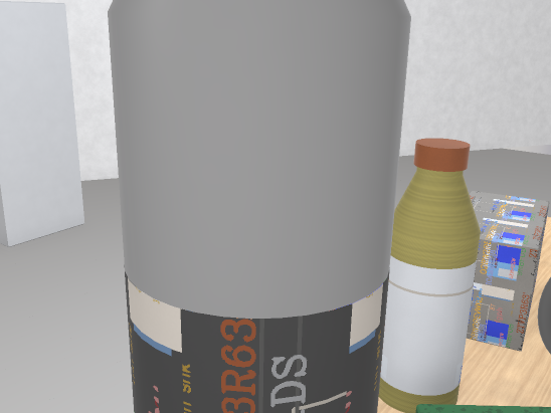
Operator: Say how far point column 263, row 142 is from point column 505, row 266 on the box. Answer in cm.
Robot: 33.3cm.
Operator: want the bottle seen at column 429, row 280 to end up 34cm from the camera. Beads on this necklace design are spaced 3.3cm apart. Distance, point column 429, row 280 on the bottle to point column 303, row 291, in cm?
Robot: 19.6cm.
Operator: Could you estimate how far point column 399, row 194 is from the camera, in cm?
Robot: 336.3cm.
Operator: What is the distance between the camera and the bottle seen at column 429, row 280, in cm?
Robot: 33.5cm.
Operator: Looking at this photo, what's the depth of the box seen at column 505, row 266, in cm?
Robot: 42.4cm.
